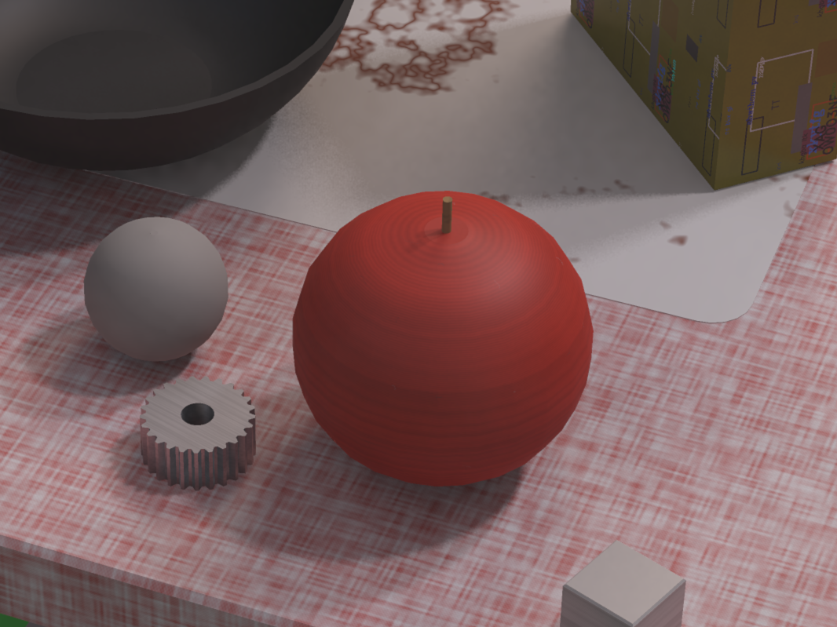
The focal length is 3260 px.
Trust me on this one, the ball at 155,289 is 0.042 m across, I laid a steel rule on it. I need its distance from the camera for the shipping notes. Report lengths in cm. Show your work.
Real size ≈ 4.2 cm, as given
Edges: (84, 289), (228, 289)
Size in the image = 228 − 84 = 144 px
Distance = focal length × real size / size in the image = 3260 × 4.2 / 144 = 95.1 cm
